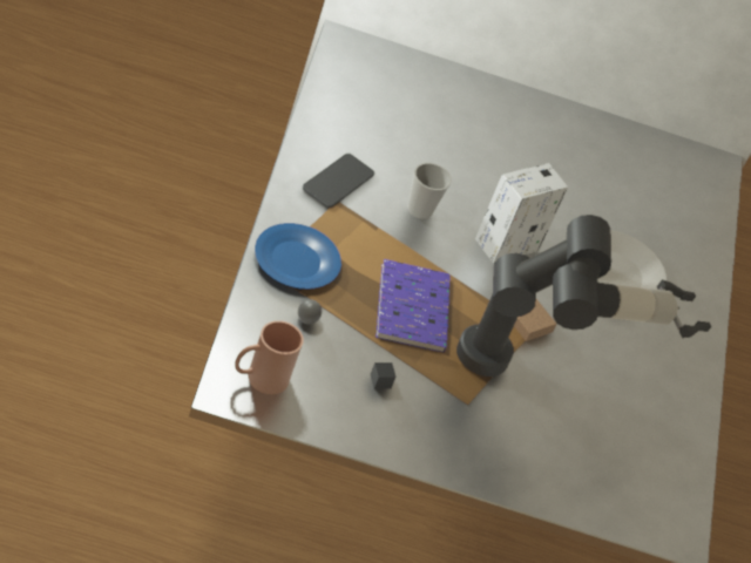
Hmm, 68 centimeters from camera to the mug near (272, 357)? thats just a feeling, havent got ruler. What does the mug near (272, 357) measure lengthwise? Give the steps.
Depth ≈ 330.7 cm
Edges: (251, 383), (298, 331)
Size in the image = √((298 − 251)² + (383 − 331)²) = 70 px
Focal length ≈ 2000 px
True size = depth × size in the image ÷ focal length = 330.7 × 70 ÷ 2000 = 11.6 cm
